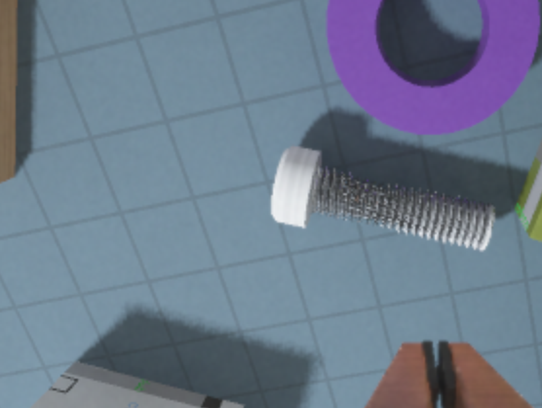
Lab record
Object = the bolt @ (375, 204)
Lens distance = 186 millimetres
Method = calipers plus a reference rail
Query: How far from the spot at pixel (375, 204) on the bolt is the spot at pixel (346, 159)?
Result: 22 millimetres
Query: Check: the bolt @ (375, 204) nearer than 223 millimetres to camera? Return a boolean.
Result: True
